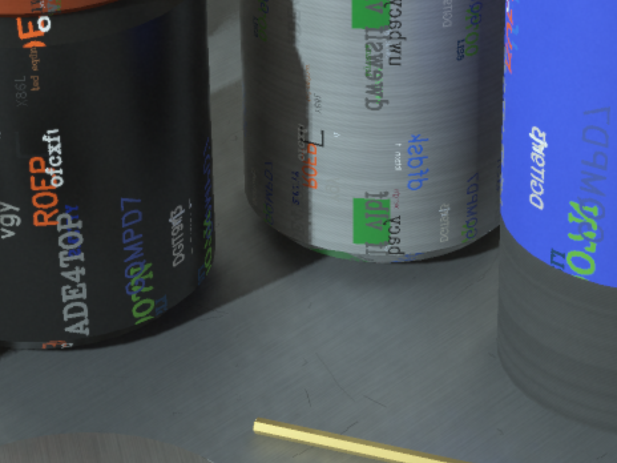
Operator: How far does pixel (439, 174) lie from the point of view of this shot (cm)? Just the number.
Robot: 63.1
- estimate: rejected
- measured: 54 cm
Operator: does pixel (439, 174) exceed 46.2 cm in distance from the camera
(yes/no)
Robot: yes
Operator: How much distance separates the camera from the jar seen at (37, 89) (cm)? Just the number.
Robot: 48.9
